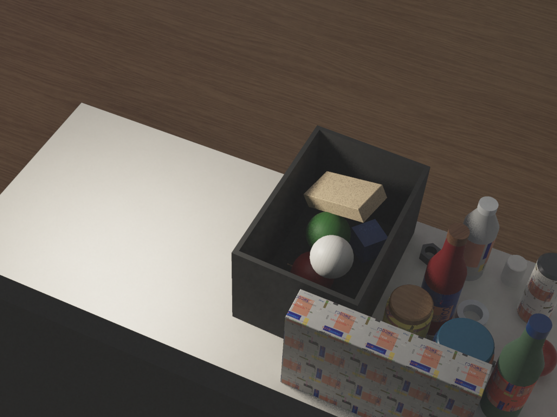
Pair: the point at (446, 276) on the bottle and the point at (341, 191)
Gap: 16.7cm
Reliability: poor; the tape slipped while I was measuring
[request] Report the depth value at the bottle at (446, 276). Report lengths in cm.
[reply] 126.4cm
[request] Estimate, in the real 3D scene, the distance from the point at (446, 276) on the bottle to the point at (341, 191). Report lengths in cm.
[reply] 21.3cm
